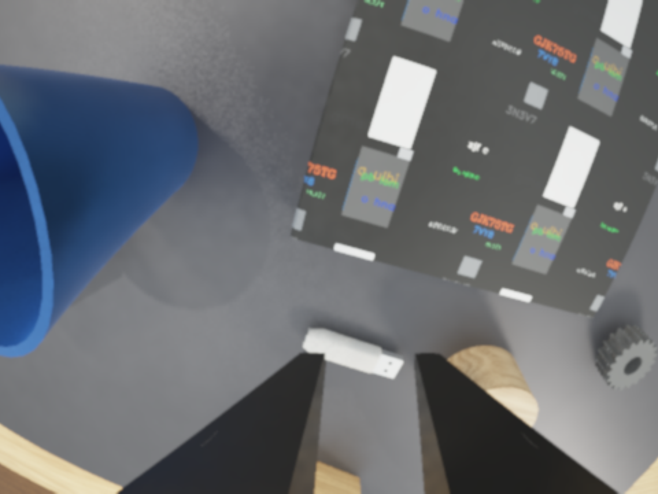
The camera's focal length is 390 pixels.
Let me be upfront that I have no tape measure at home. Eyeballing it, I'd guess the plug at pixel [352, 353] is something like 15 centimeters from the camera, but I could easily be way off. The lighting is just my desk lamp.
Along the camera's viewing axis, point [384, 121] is 12.8 centimeters out.
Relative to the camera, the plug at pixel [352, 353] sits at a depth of 18 centimeters.
